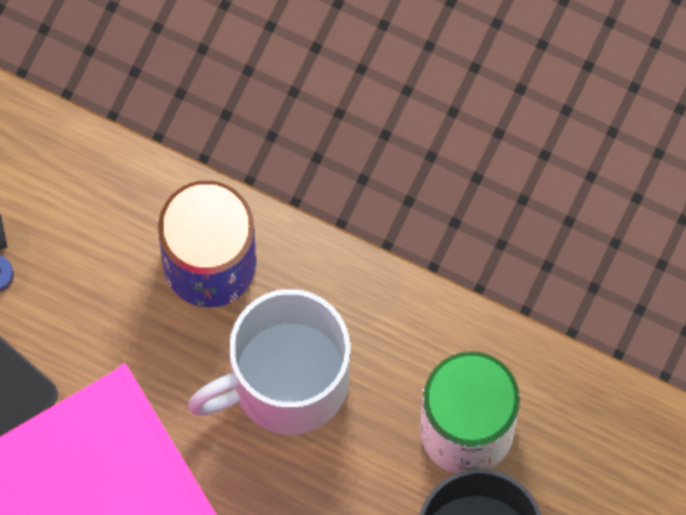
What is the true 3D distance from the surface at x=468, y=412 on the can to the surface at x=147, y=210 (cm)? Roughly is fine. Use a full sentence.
Measured in 3D, the distance from the surface at x=468, y=412 on the can to the surface at x=147, y=210 is 31 cm.
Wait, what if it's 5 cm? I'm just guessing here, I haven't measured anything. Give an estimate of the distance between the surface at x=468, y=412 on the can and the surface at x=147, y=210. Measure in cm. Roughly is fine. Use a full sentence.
Between the surface at x=468, y=412 on the can and the surface at x=147, y=210, the distance is 31 cm.
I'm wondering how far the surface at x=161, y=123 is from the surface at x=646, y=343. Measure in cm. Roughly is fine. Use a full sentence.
Measured in 3D, the distance from the surface at x=646, y=343 to the surface at x=161, y=123 is 47 cm.
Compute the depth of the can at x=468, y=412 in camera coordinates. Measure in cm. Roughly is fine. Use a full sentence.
Measured from the camera, the can at x=468, y=412 is 354 cm away.
